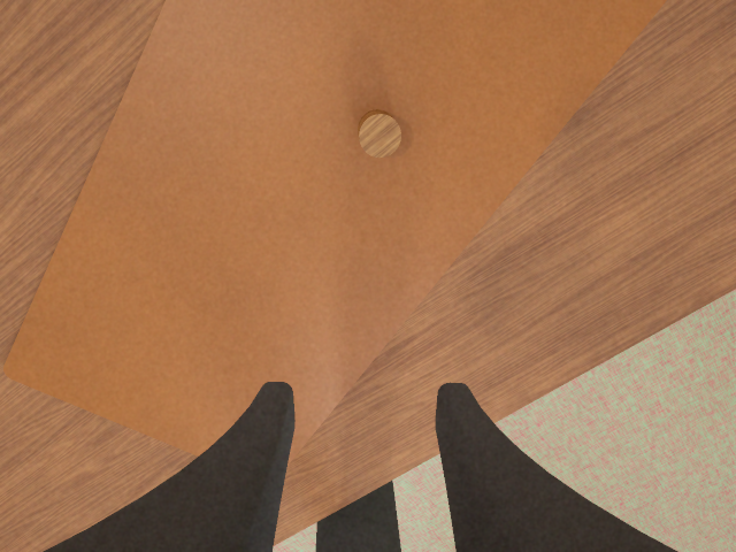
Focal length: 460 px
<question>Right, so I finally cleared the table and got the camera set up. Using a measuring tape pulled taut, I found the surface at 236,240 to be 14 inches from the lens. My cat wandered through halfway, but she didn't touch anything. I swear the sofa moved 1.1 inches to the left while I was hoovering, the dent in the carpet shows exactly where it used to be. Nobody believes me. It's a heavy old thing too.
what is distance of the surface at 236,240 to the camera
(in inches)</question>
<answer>14 inches</answer>
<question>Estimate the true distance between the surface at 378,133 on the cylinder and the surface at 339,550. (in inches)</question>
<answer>17.3 inches</answer>
